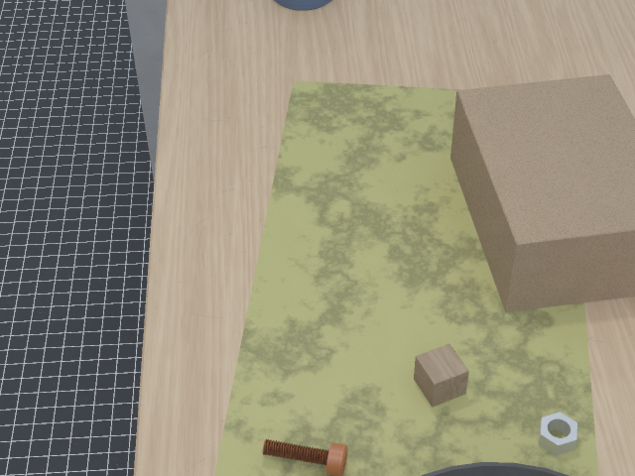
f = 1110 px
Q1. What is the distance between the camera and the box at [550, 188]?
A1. It's about 882 millimetres away.

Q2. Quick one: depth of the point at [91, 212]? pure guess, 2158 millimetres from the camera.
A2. Roughly 2219 millimetres from the viewpoint.

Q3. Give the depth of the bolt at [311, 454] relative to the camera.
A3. Close to 787 millimetres.

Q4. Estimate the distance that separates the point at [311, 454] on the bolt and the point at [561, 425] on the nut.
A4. Around 185 millimetres, point to point.

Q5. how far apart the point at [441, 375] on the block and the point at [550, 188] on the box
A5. About 181 millimetres apart.

